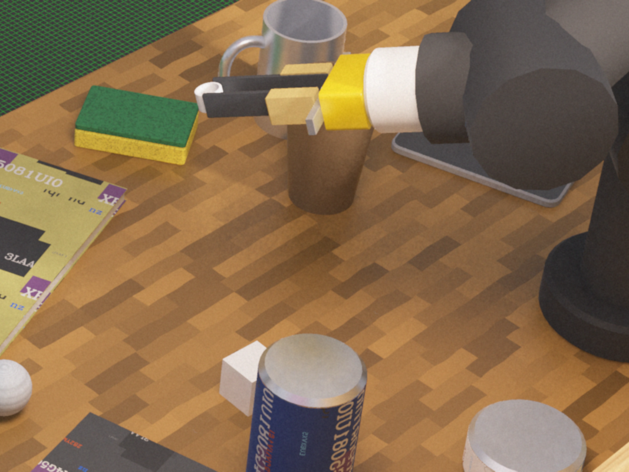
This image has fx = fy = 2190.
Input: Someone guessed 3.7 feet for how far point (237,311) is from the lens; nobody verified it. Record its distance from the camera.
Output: 5.5 feet
